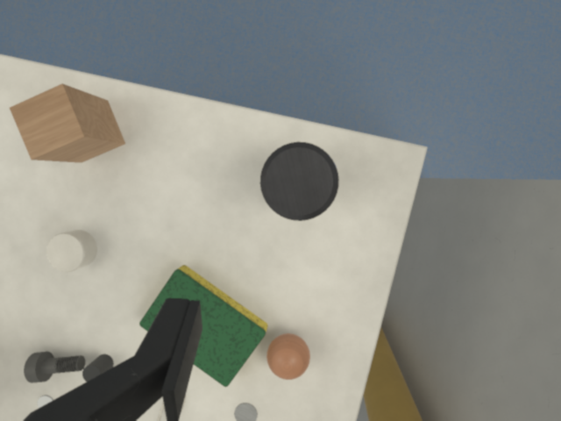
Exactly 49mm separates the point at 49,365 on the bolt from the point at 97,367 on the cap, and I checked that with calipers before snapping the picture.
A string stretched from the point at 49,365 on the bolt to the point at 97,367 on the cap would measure 49mm.
